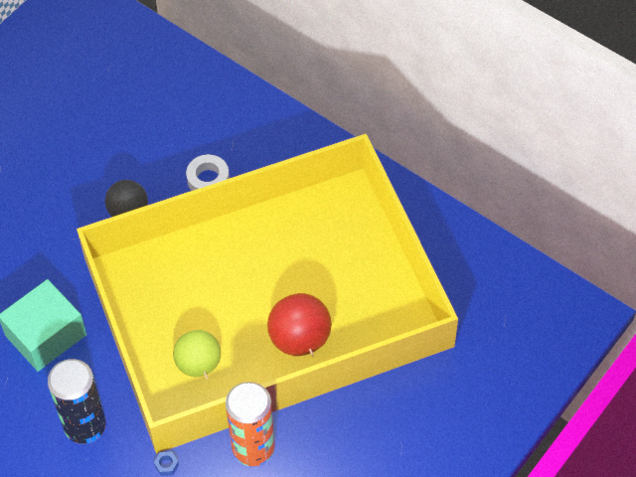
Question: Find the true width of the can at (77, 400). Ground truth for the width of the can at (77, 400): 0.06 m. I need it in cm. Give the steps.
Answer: Physical size ~ 6.0 cm (as stated)
No estimate is needed, so the answer is 6.0 cm.
